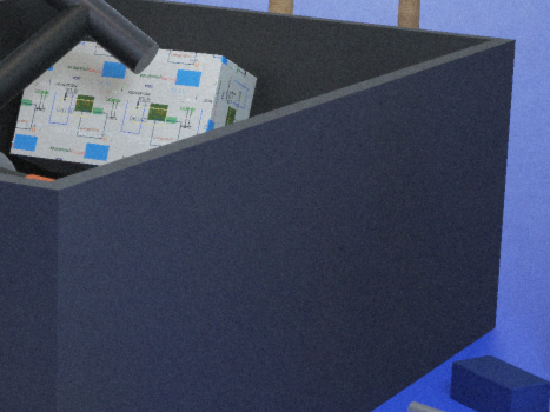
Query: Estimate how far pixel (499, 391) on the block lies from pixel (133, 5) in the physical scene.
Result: 47.9 cm
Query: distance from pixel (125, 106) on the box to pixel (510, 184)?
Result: 60.9 cm
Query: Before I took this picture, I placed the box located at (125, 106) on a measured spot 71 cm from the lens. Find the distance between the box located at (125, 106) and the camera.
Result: 71 cm
